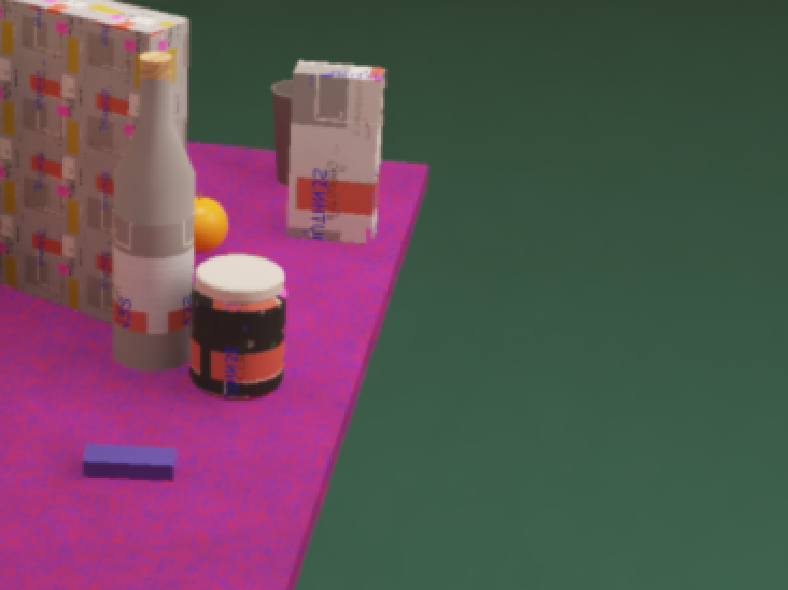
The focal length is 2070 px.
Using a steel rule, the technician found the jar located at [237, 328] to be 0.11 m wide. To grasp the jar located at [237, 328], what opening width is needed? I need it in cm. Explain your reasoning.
Physical size: about 11.0 cm (given)
No estimate is needed, so the answer is 11.0 cm.
